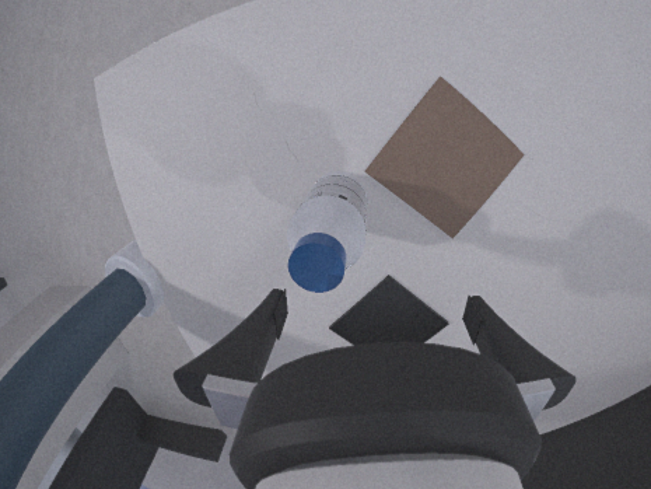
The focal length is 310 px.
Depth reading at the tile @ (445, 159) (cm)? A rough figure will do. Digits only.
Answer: 23
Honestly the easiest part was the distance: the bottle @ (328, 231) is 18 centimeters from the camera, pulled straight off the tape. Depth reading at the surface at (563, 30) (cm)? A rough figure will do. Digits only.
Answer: 18
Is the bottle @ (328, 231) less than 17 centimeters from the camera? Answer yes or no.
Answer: No
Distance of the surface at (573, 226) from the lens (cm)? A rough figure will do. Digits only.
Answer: 26
